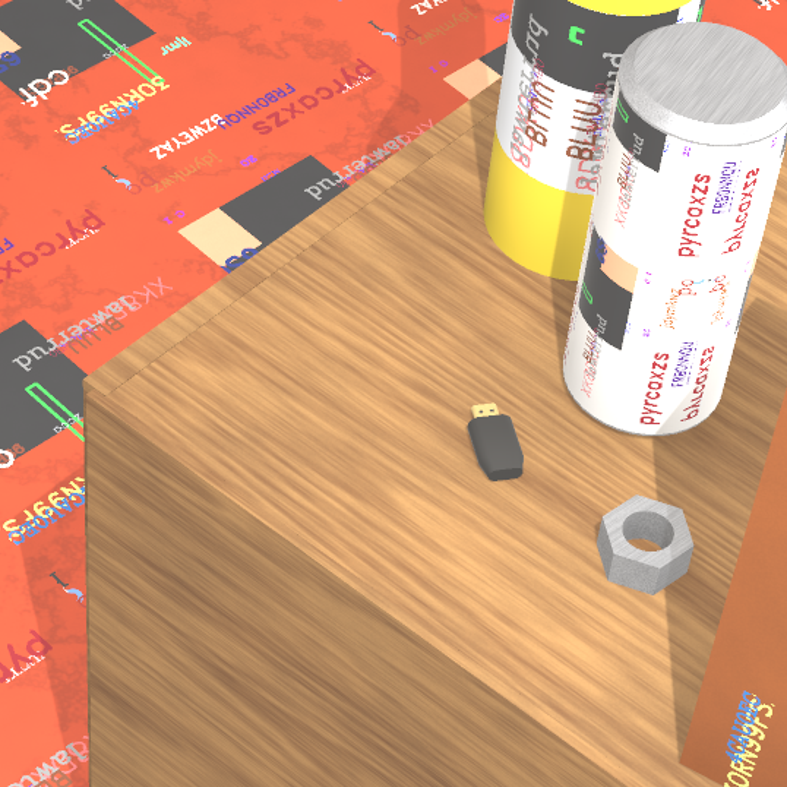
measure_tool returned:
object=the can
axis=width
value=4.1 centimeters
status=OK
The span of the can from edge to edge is 4.1 centimeters.
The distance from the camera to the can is 61.4 centimeters.
